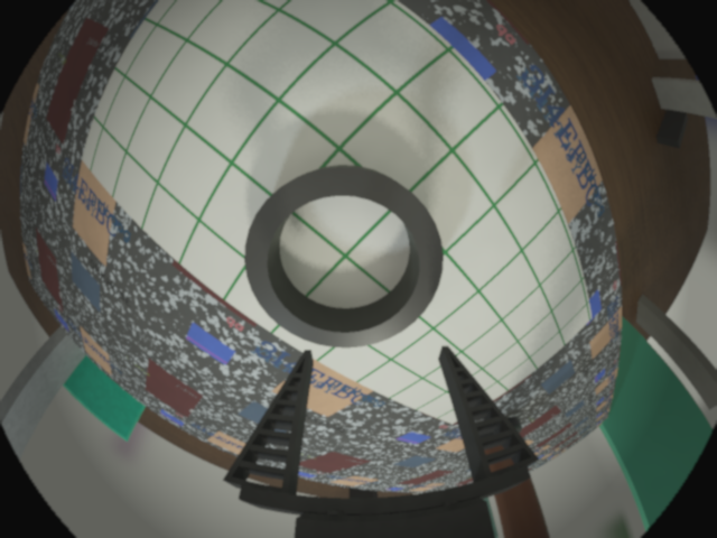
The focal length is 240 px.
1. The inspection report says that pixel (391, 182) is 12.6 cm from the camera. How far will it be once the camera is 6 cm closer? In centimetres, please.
It works out to 6.6 cm.
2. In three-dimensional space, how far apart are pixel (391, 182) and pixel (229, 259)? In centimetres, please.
I get 14 cm.
